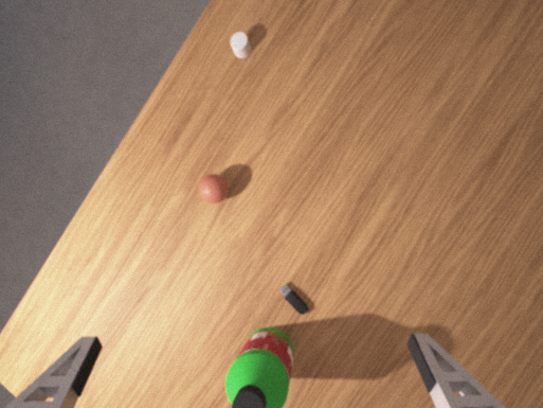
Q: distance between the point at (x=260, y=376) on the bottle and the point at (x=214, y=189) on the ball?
I get 22.4 centimeters.
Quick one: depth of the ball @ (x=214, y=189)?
It's roughly 39.7 centimeters from the lens.
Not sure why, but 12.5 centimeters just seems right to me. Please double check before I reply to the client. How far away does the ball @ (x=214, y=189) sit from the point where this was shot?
Its depth is about 39.7 centimeters.
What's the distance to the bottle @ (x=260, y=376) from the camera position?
About 29.4 centimeters.
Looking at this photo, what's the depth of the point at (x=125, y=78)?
Its depth is about 138.1 centimeters.
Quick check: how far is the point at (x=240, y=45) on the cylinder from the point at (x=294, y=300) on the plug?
approx 35.1 centimeters
